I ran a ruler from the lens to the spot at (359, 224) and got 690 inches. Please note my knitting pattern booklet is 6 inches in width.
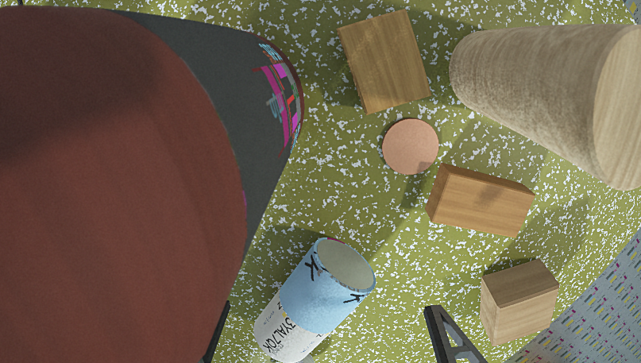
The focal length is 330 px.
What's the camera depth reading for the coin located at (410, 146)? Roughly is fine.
5 inches
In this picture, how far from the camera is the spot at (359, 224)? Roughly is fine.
It looks closer to 6 inches, so I'd double-check that 690 inches.
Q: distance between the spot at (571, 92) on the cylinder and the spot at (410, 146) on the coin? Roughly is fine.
3 inches
